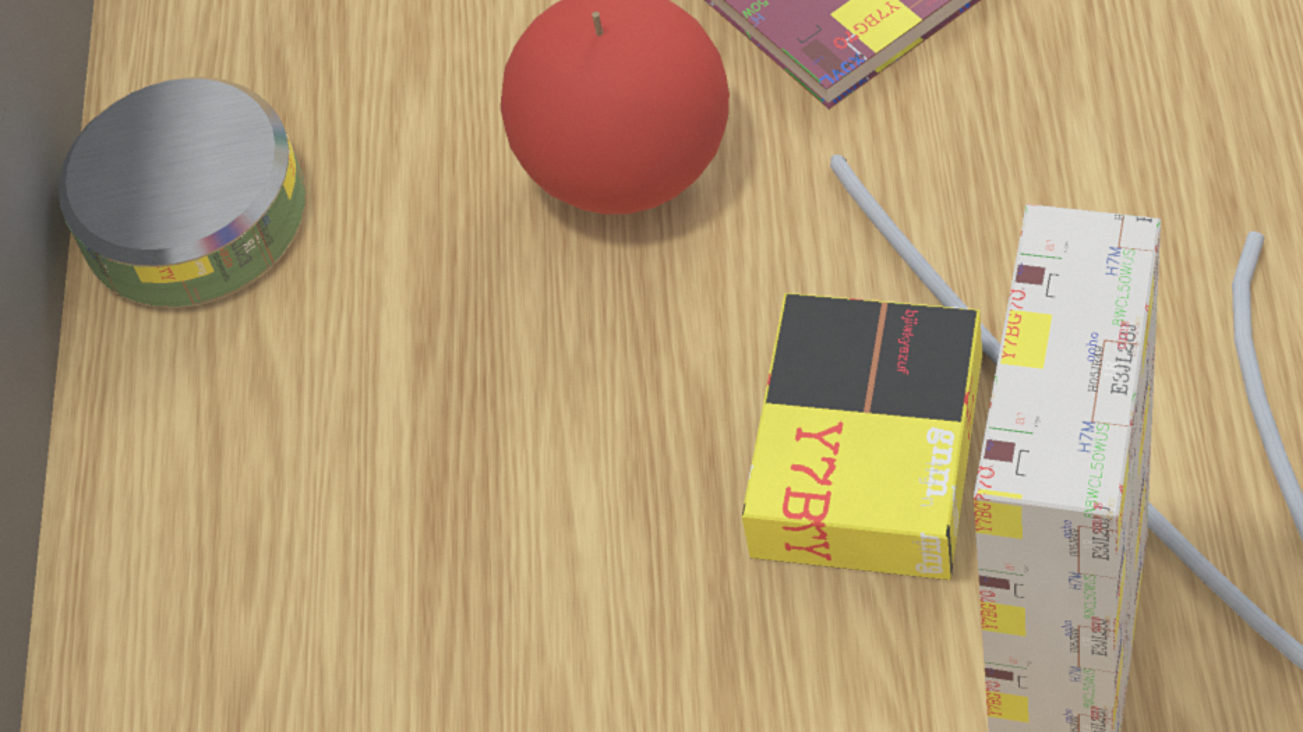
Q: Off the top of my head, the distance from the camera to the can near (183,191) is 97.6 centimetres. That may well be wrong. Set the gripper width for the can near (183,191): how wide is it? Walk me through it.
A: Depth ≈ 94.6 cm
Endpoints: (73, 236), (292, 148)
Apparent size = √((292 − 73)² + (236 − 148)²) = 236 px
Focal length ≈ 2650 px
Actual size = depth × apparent size ÷ focal length = 94.6 × 236 ÷ 2650 = 8.4 cm
